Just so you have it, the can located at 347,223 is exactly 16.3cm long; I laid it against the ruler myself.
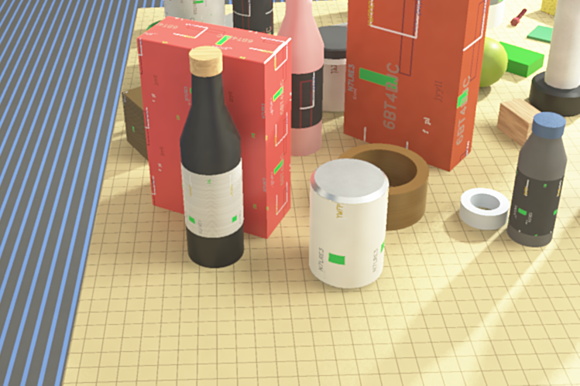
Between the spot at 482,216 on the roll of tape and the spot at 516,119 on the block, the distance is 25.4cm.
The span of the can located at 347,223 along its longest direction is 16.3cm.
